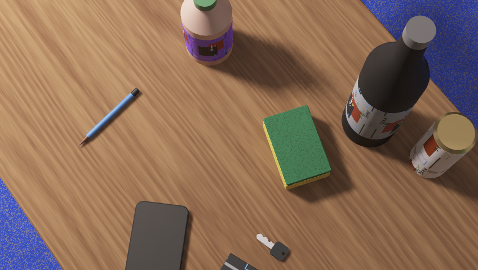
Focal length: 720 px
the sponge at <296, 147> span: 10 cm
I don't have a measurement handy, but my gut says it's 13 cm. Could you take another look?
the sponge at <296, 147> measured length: 10 cm
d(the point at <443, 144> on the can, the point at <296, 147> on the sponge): 20 cm
